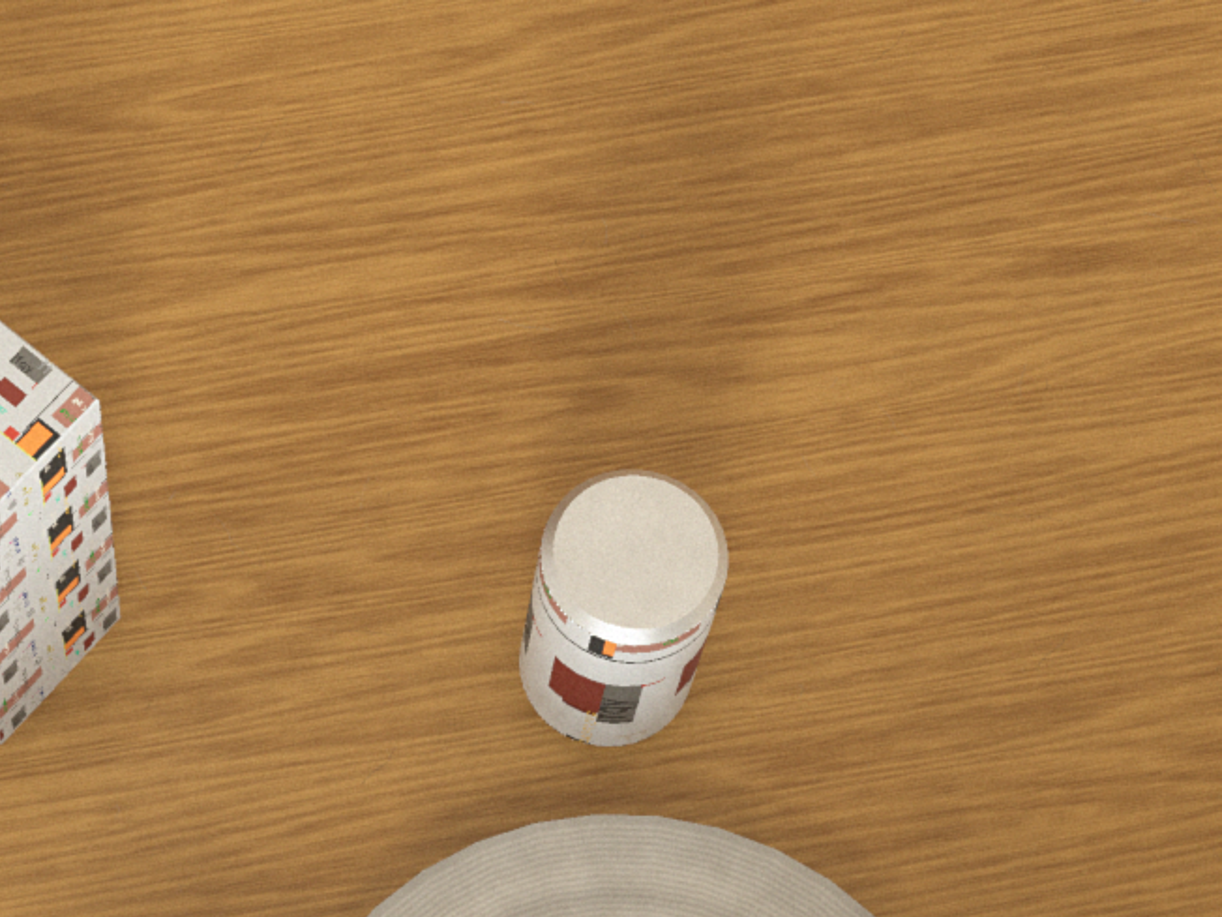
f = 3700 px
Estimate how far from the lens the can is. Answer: 1.29 metres
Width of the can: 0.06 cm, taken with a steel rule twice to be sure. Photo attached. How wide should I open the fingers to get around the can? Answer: It looks closer to 0.06 metres, so I'd double-check that 0.06 cm.
